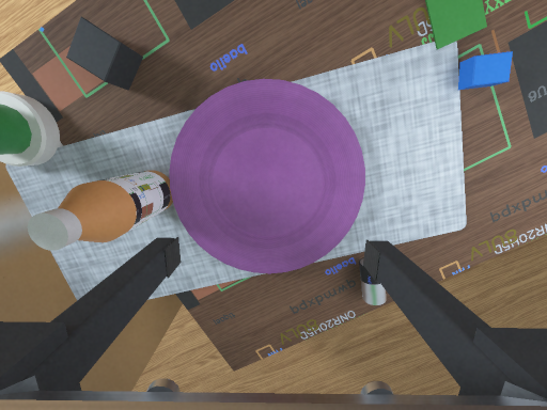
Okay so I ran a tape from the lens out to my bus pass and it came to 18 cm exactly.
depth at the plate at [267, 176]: 32 cm.
